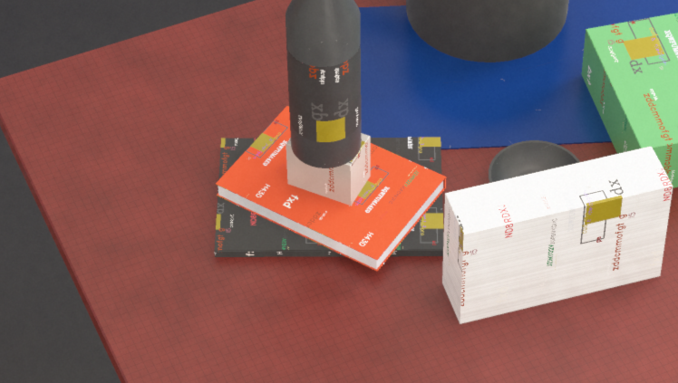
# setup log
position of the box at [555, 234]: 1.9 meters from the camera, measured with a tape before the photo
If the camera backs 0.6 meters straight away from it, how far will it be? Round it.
2.5 meters.

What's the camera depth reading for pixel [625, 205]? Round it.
1.9 meters.

